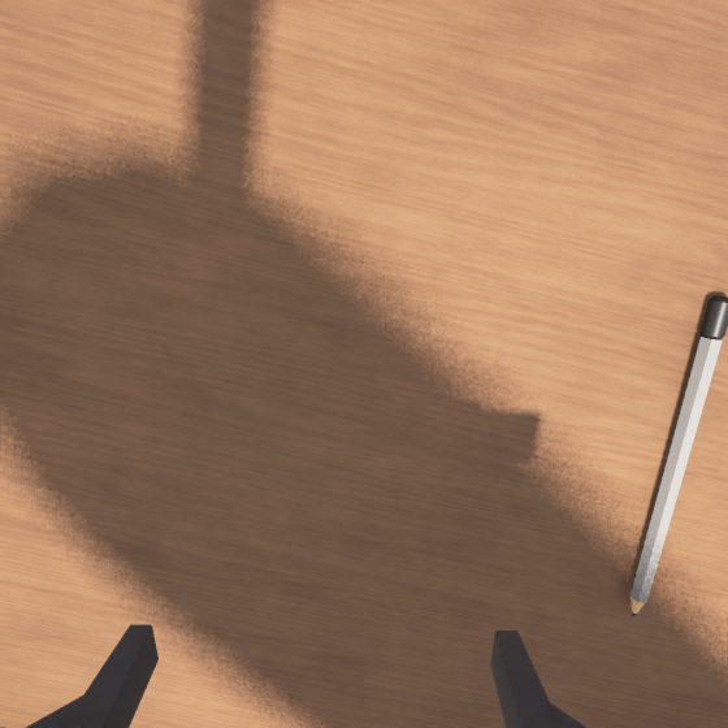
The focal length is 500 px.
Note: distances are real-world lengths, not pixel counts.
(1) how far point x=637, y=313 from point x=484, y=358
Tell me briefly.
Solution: Between point x=637, y=313 and point x=484, y=358, the distance is 5.3 centimetres.
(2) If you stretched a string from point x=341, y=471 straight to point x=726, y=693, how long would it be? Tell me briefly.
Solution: The Euclidean distance from point x=341, y=471 to point x=726, y=693 measures 20.7 centimetres.
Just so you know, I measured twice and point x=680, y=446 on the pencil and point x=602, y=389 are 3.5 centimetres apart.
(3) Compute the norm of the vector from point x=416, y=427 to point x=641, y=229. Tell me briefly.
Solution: Straight-line distance, point x=416, y=427 to point x=641, y=229: 10.1 centimetres.
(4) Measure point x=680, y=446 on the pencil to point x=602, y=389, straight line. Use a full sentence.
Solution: Going straight from point x=680, y=446 on the pencil to point x=602, y=389 covers 3.5 centimetres.
